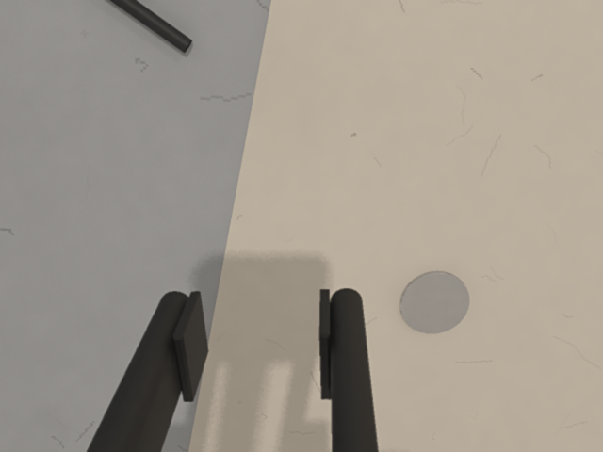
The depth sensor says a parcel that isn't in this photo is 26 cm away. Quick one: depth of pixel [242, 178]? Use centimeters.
18.3 cm
